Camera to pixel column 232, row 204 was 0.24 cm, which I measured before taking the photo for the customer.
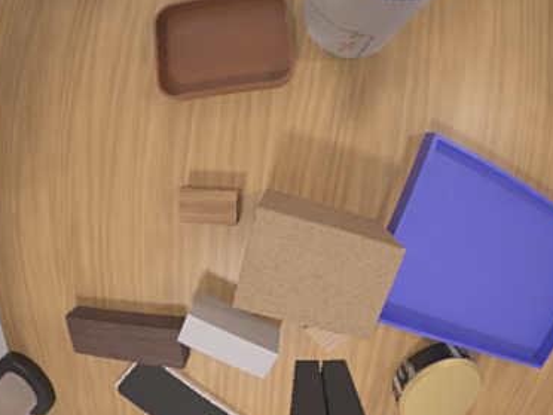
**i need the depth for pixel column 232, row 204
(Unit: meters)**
I think there's been a mix-up: it looks like 0.24 m, not 0.24 cm.

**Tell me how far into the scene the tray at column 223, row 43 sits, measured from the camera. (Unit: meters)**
That's 0.23 m.

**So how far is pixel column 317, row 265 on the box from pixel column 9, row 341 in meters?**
Close to 0.38 m.

